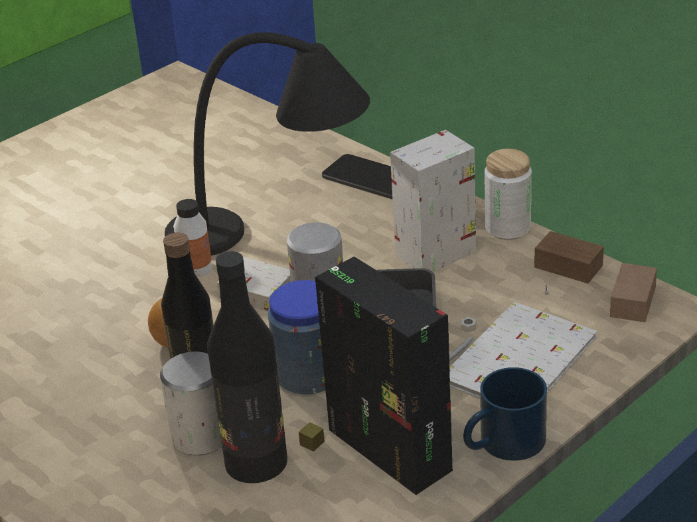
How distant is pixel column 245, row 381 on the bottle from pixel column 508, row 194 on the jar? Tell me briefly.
Straight line: 0.6 meters.

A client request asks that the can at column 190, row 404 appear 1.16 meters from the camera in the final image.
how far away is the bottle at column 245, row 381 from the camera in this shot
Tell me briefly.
Close to 1.67 meters.

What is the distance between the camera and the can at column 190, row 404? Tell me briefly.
Depth: 1.75 meters.

